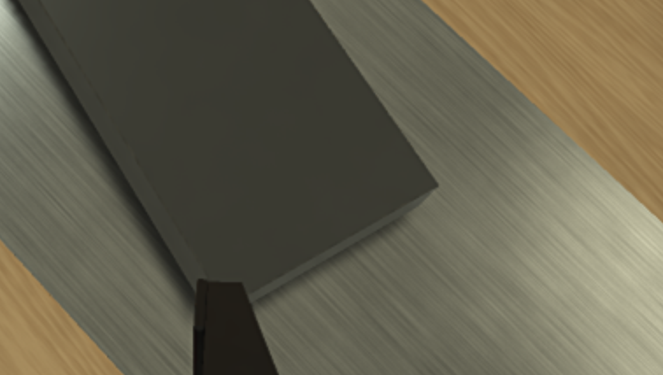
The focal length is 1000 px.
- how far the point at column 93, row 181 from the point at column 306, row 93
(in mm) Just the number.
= 91
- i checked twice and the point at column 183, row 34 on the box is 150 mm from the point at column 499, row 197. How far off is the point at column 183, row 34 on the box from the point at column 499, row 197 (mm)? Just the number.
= 150
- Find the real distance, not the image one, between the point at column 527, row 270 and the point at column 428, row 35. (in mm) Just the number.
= 112
